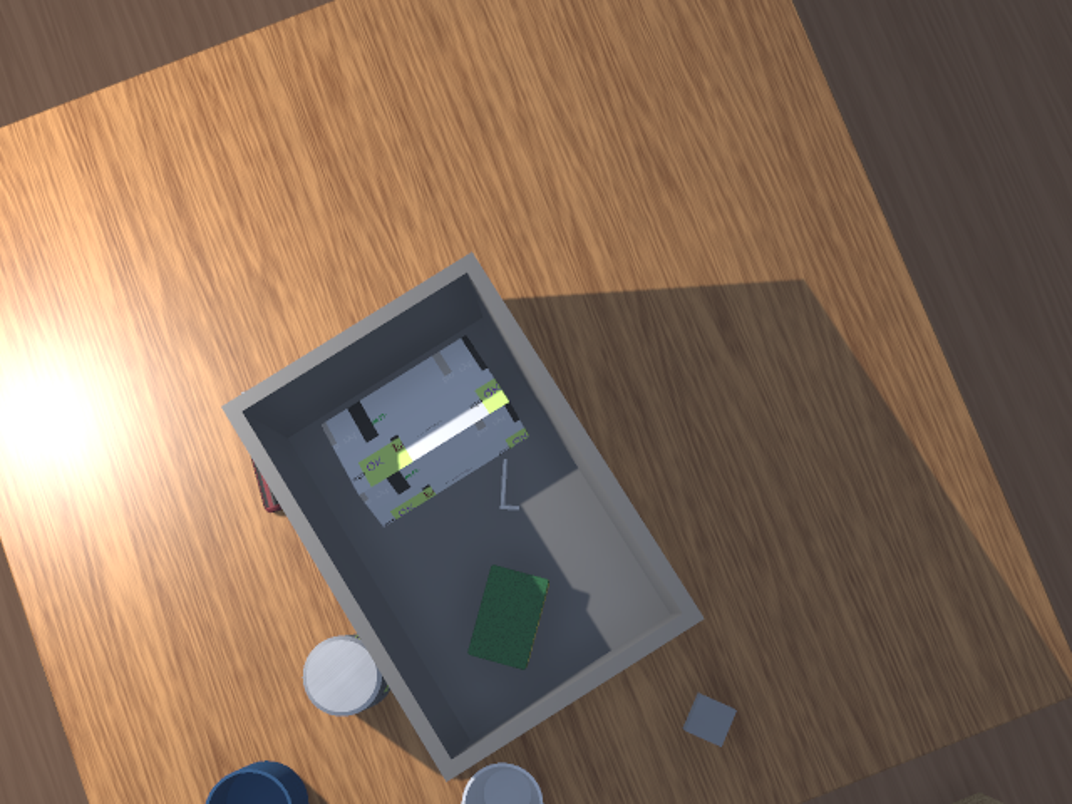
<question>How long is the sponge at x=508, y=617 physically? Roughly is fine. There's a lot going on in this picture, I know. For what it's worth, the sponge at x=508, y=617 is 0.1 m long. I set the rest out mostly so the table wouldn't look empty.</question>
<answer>0.1 m.</answer>
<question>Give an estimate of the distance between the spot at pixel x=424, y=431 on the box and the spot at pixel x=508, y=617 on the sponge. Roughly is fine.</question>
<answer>About 0.2 m.</answer>
